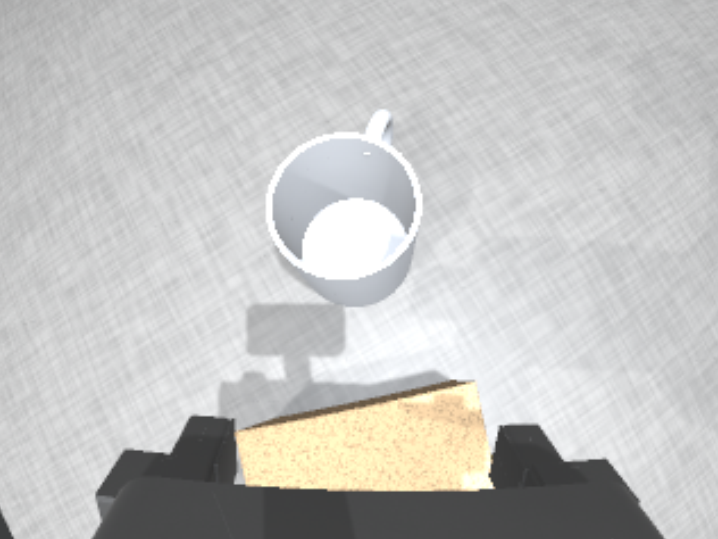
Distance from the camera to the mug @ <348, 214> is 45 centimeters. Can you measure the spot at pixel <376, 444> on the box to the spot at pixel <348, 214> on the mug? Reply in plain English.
Between the spot at pixel <376, 444> on the box and the spot at pixel <348, 214> on the mug, the distance is 21.9 centimeters.
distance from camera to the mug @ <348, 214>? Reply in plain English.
The camera is separated from the mug @ <348, 214> by 45 centimeters.
